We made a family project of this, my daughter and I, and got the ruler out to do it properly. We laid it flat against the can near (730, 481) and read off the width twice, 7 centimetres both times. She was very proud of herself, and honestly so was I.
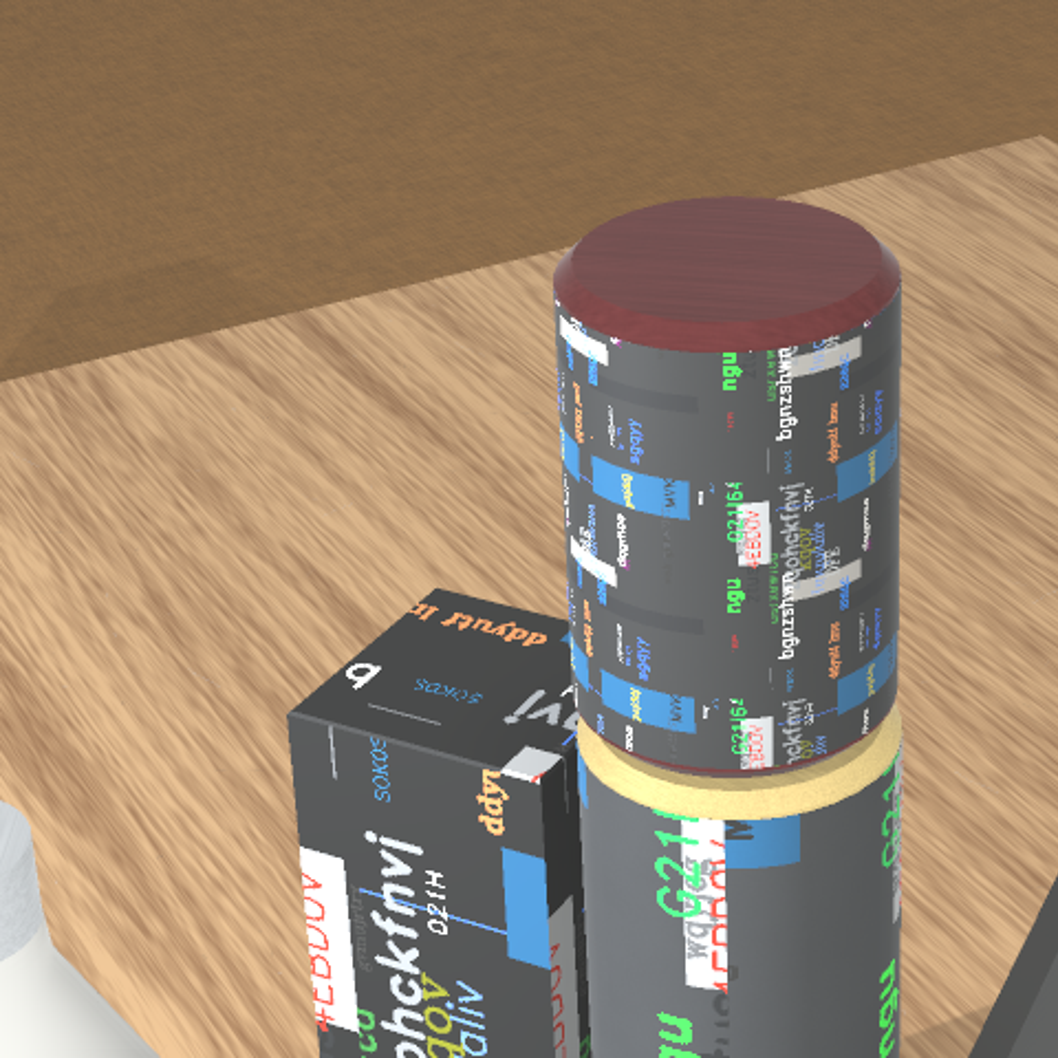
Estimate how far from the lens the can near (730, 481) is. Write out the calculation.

True size = 7.0 cm (as stated)
Opposite edges: (563, 487), (898, 487)
Apparent size = 898 − 563 = 335 px
Focal length ≈ 3250 px
Distance from the camera = focal length × true size ÷ apparent size = 3250 × 7.0 ÷ 335 = 67.9 cm
